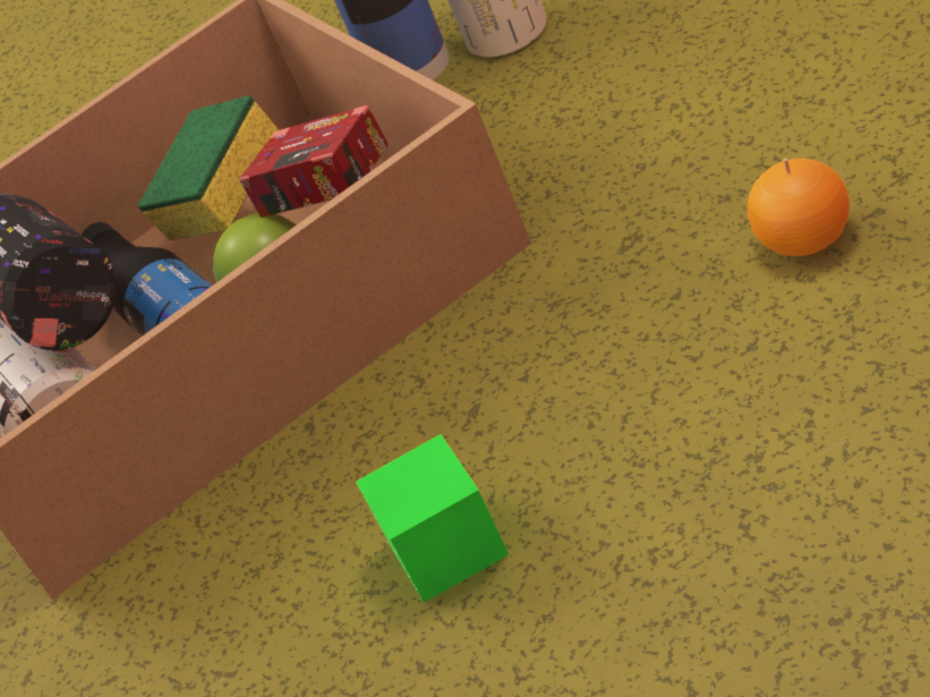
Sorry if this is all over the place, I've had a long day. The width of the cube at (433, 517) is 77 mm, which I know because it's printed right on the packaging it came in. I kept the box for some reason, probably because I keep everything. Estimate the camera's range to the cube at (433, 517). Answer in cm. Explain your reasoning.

Physical span = 7.7 cm (as stated)
Edge pixels: (388, 542), (478, 492)
Span in the image = sqrt((478 - 388)**2 + (542 - 492)**2) = 103 px
Focal length ~ 1820 px
Depth = focal length * physical span / span in the image = 1820 * 7.7 / 103 = 136.1 cm
